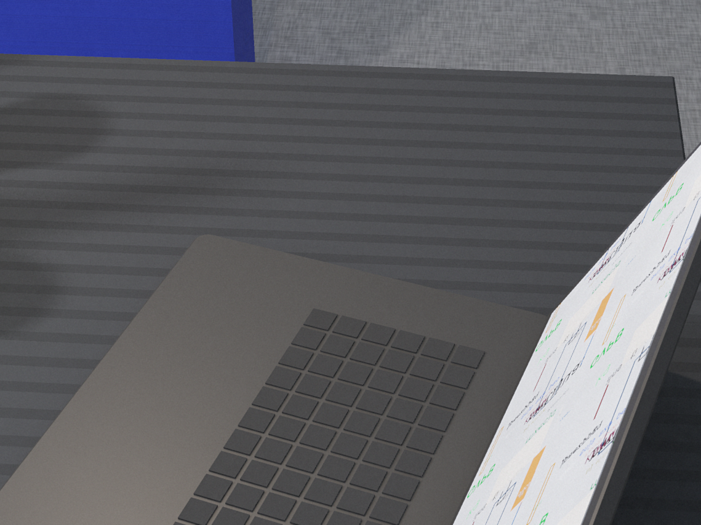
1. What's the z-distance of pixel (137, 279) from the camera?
41 inches
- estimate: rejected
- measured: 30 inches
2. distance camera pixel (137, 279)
30 inches
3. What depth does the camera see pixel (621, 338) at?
22 inches
